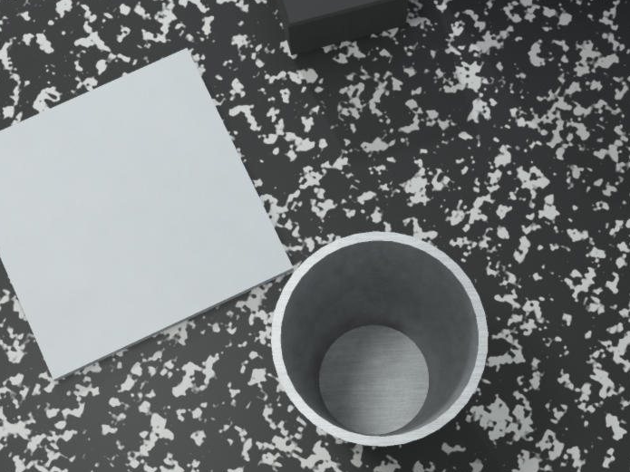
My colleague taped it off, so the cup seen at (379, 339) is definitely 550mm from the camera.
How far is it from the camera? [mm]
550mm
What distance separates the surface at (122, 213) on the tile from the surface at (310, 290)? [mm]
119mm
